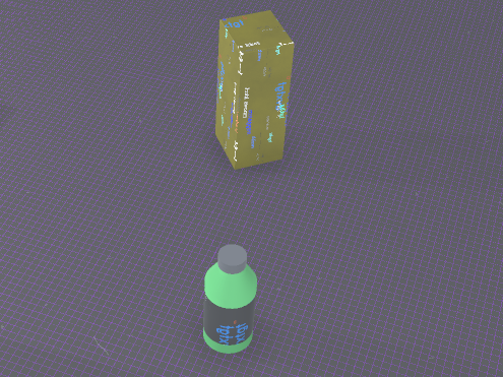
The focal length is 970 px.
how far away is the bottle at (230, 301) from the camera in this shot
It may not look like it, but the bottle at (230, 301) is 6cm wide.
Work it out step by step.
Real span = 6.0 cm (from the question)
Opposite edges: (205, 297), (255, 299)
Span in pixels = sqrt((255 - 205)^2 + (299 - 297)^2) = 50 px
Depth = focal length * real span / span in pixels = 970 * 6.0 / 50 = 116.4 cm
